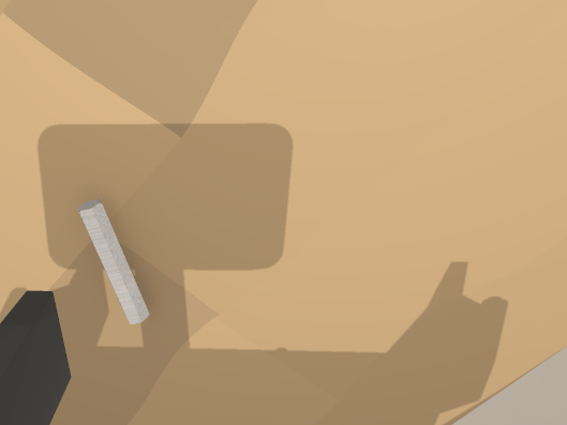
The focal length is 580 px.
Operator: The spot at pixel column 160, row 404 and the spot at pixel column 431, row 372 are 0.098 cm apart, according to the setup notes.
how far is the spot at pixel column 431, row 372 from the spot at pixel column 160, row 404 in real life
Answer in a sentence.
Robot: It looks closer to 0.098 m, so I'd double-check that 0.098 cm.
